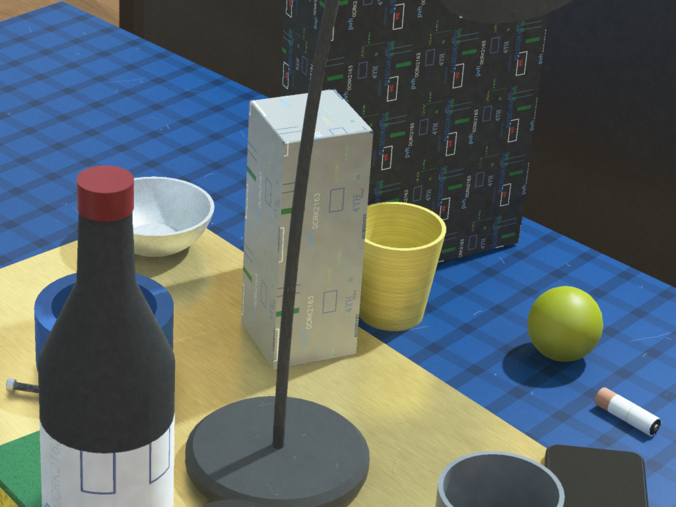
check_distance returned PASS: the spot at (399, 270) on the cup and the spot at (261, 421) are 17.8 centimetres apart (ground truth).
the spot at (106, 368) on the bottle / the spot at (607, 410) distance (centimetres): 47.2
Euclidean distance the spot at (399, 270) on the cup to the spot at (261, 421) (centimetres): 17.8
